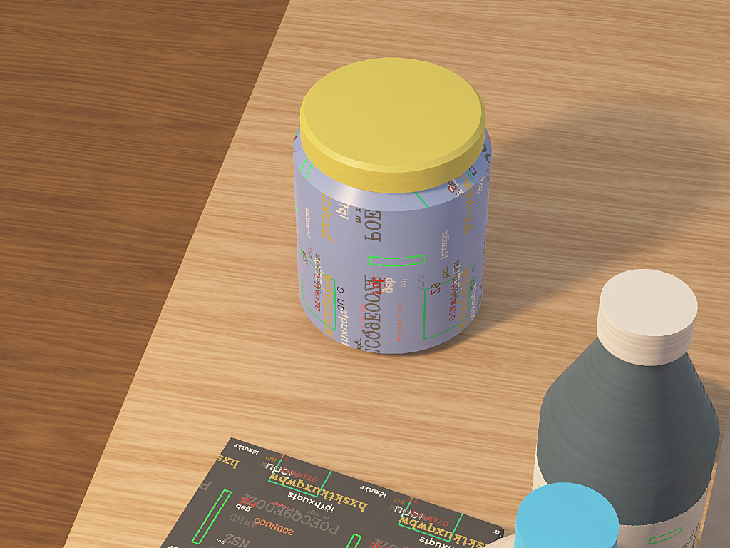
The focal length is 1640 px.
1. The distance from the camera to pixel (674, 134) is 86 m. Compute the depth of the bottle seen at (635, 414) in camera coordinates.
51.8 centimeters.
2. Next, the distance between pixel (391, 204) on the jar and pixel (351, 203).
1.7 centimeters.
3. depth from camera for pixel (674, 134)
About 86.3 centimeters, going by the photo. Is 86 m a typo?
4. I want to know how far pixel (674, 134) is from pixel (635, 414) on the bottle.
37.3 centimeters.
